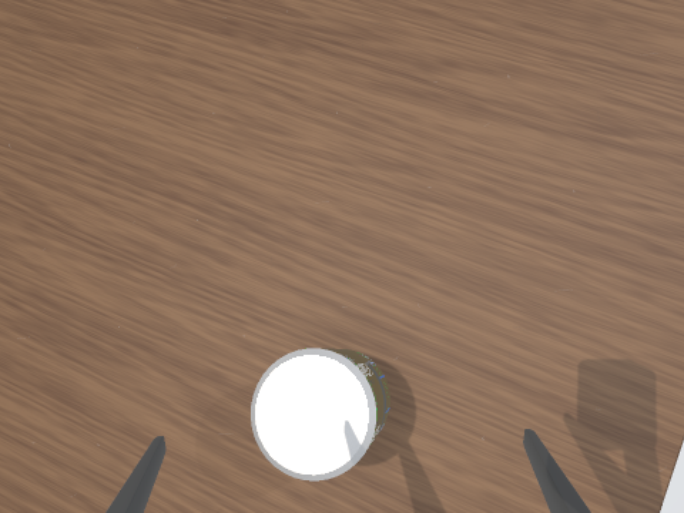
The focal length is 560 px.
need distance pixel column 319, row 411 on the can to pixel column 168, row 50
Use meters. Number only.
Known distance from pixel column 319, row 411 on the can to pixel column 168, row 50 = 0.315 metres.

0.315

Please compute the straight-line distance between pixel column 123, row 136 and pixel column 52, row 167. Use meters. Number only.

0.063

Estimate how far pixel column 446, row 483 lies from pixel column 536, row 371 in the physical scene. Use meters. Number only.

0.092

